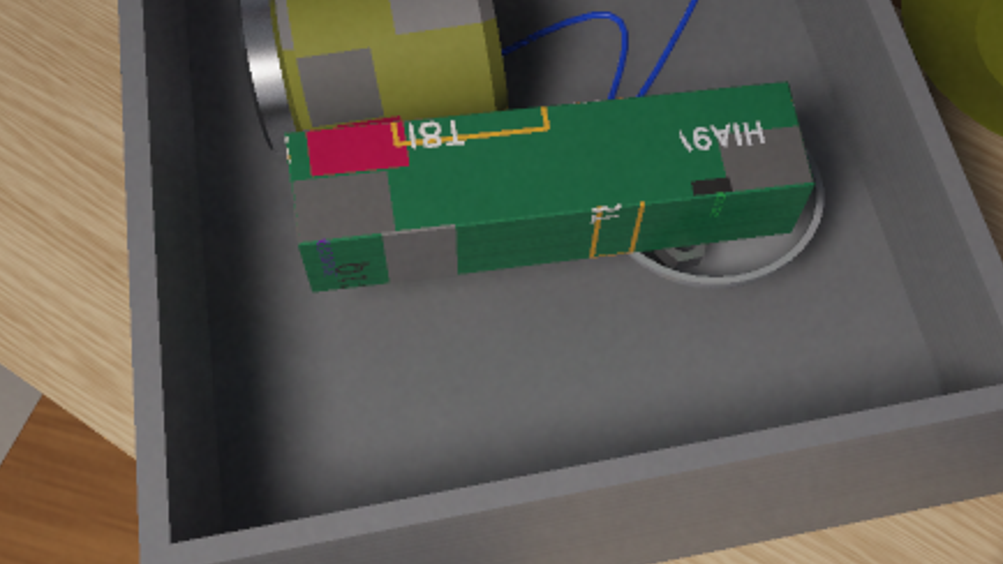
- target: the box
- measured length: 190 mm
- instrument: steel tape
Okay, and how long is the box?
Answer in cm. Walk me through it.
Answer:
Real size = 19.0 cm (given)
So the length is 19.0 cm.
